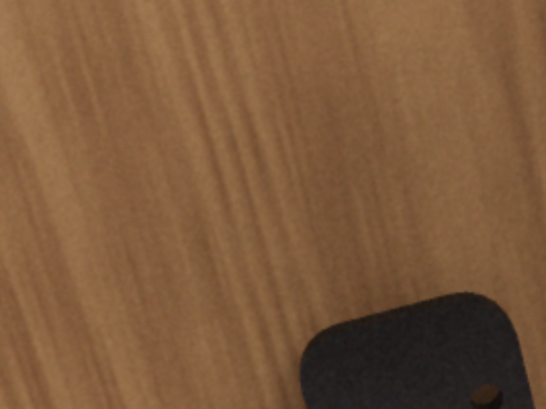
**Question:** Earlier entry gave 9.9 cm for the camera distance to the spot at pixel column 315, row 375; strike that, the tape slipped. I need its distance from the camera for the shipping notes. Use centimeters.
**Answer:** 12.4 cm

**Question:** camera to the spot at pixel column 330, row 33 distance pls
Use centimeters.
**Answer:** 11.7 cm

